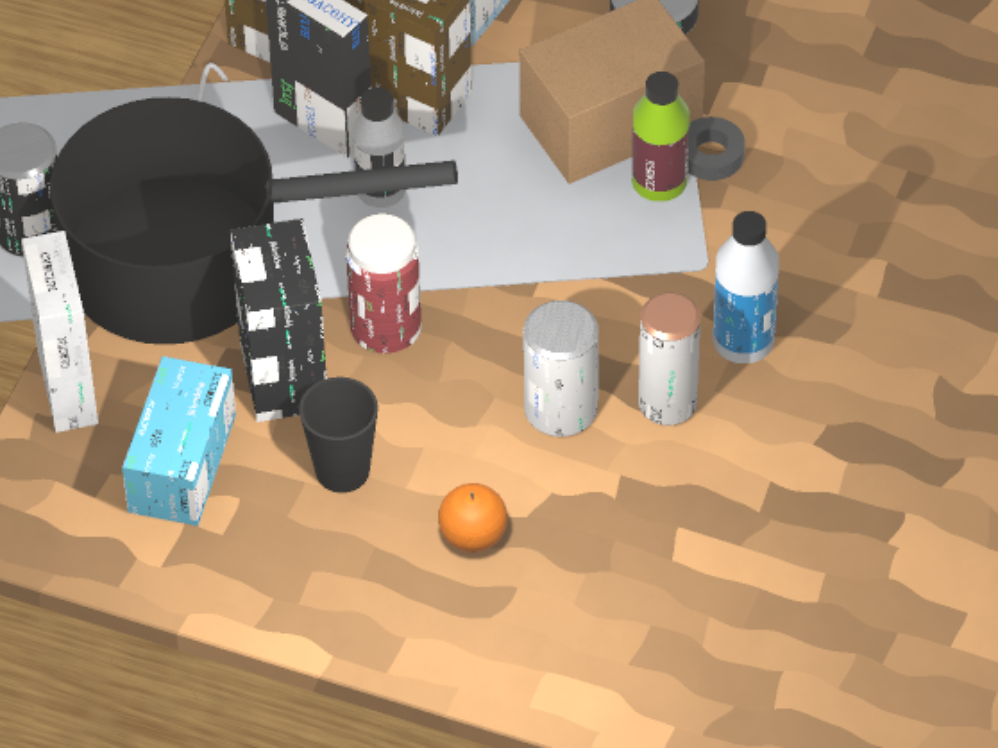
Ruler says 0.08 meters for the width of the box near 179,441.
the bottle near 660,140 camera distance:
4.22 meters
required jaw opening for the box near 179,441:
0.08 meters
